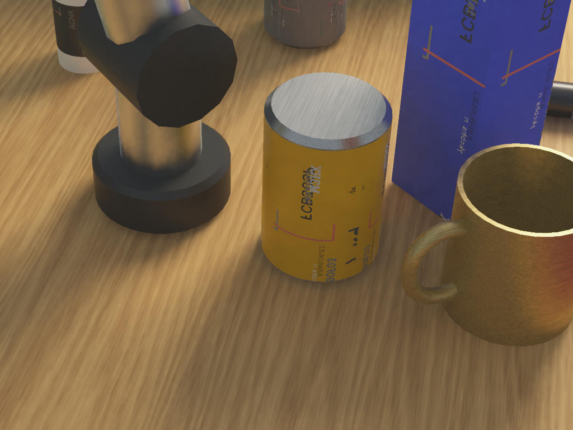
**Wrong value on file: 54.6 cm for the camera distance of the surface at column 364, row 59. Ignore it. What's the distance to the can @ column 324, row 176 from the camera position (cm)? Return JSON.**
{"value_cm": 65.2}

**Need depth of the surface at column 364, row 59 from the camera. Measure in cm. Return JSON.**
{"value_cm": 90.2}

